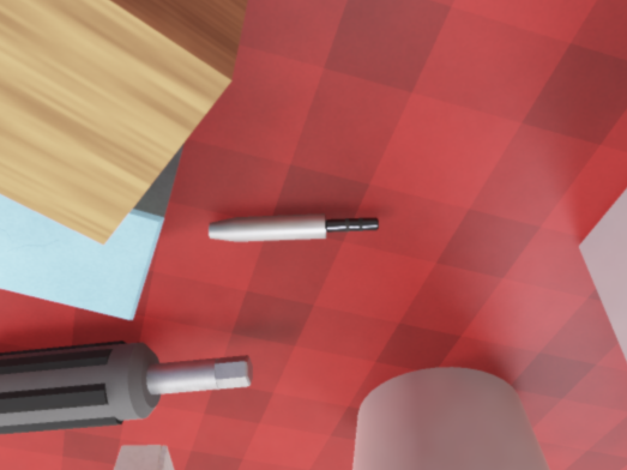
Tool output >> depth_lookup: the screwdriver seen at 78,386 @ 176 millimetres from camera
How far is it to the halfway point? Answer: 88 millimetres
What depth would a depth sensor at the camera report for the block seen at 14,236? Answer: 127 millimetres
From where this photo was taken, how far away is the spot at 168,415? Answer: 218 millimetres
